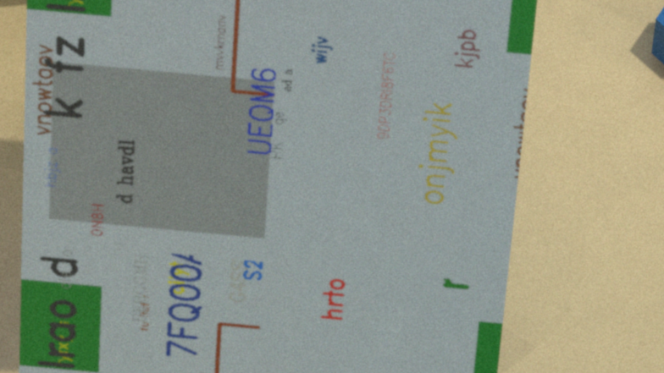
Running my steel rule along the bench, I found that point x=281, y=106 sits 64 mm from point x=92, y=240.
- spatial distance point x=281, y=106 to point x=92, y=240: 64 mm.
